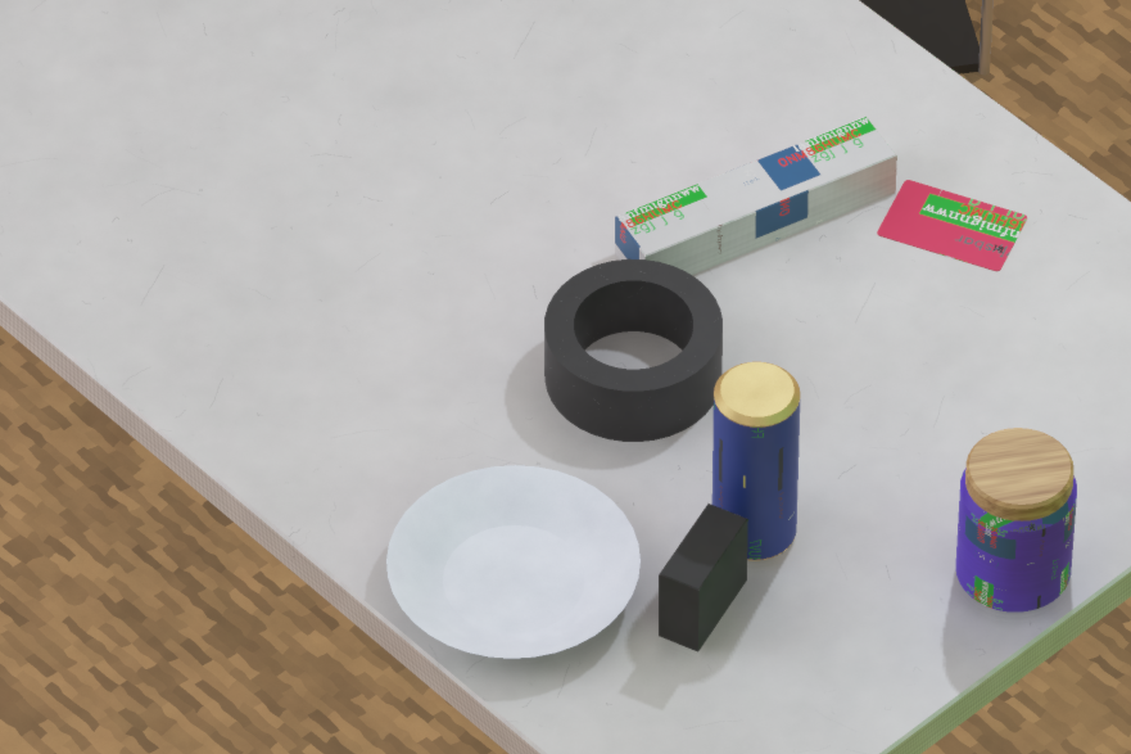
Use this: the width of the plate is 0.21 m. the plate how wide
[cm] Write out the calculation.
True span = 21.0 cm (from the question)
There's nothing to calculate: the width is 21.0 cm.
